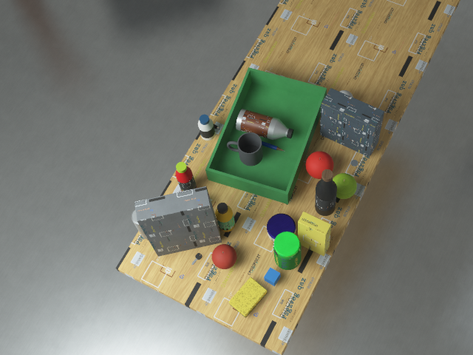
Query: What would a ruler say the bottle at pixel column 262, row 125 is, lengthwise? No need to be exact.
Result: 0.2 meters.
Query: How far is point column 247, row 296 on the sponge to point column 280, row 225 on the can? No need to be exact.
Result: 0.2 meters.
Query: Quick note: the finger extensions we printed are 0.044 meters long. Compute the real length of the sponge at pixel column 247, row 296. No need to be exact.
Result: 0.1 meters.
